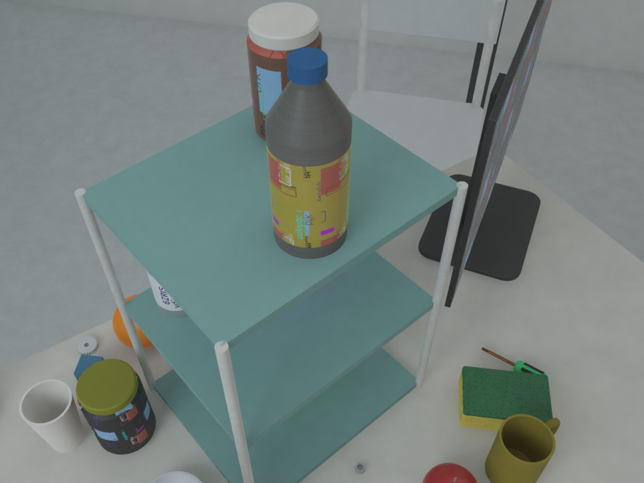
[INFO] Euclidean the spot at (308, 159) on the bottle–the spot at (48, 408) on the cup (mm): 574
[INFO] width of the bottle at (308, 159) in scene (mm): 67
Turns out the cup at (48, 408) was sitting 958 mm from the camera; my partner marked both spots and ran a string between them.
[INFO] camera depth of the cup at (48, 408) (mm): 958
